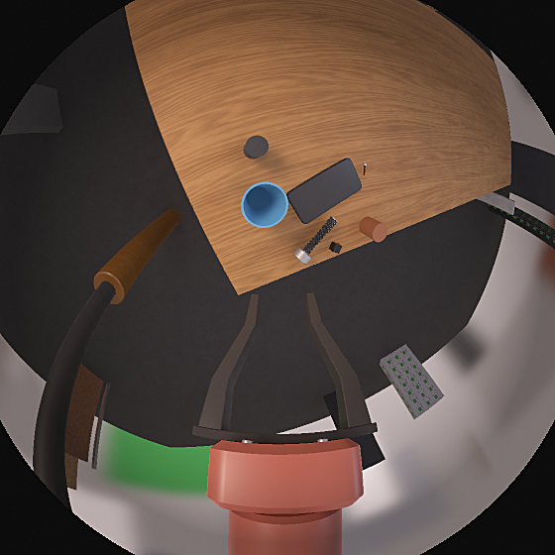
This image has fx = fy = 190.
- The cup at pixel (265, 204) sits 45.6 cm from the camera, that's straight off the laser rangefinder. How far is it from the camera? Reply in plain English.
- 45.6 cm.
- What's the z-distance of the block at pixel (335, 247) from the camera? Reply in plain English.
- It's 54.4 cm away.
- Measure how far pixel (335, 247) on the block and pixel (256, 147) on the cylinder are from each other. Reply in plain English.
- 35 cm
